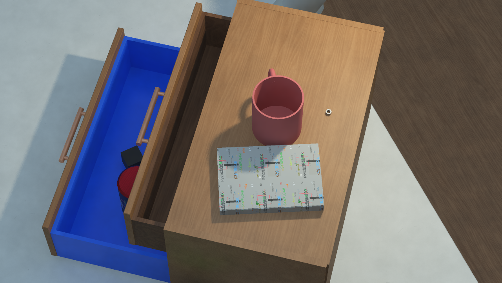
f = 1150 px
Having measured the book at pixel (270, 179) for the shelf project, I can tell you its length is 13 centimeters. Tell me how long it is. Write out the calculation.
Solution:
Real size ≈ 13.0 cm (as stated)
No estimate is needed, so the answer is 13.0 cm.
